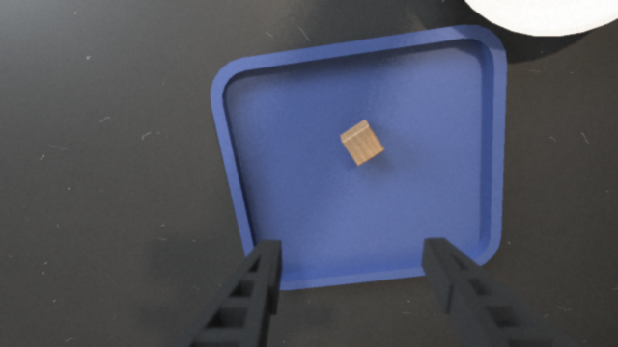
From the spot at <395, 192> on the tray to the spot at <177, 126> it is 6 inches.
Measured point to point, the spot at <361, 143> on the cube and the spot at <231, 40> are 4 inches apart.
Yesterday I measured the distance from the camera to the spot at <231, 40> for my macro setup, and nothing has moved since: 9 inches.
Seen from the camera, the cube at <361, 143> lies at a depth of 9 inches.
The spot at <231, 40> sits 9 inches from the camera.
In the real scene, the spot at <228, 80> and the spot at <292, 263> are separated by 6 inches, point to point.
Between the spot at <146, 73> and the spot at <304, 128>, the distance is 4 inches.
